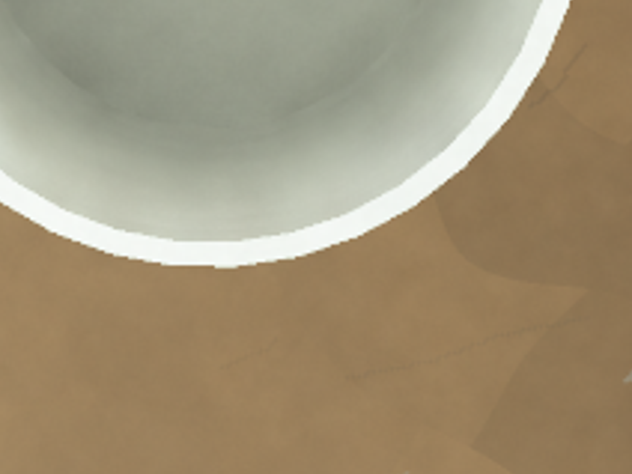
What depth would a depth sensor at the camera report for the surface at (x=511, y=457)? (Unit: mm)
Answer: Approximately 314 millimetres.
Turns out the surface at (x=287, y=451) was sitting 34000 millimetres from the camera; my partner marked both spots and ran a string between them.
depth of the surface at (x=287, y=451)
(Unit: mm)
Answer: That 34000 millimetres doesn't fit this picture. I'd estimate 311 millimetres.
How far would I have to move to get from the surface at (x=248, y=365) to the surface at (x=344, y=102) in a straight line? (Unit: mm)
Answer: 56 millimetres or so.
